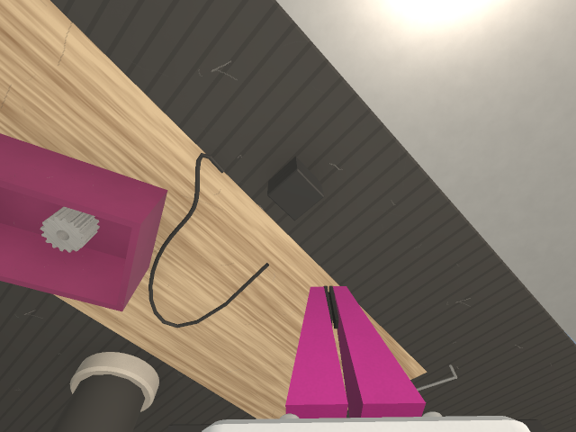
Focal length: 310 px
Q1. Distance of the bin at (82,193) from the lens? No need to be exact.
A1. Its depth is about 8 in.

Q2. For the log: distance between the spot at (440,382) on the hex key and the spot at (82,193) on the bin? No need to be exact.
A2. ~17 in

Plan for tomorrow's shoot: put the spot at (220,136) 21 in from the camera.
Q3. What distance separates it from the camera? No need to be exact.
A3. The camera is 9 in from the spot at (220,136).

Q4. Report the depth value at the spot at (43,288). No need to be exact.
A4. About 9 in.

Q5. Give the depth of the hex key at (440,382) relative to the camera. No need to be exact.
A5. Depth: 15 in.

